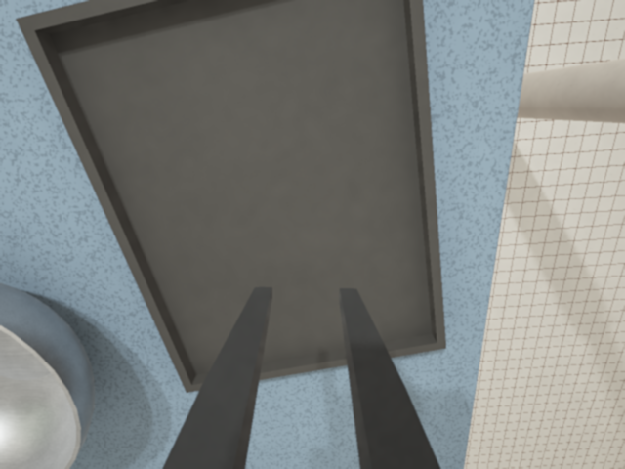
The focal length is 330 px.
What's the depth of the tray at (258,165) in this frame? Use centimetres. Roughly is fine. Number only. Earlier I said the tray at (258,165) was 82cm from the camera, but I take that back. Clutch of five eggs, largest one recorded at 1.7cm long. 23
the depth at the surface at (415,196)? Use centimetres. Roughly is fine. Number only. 24
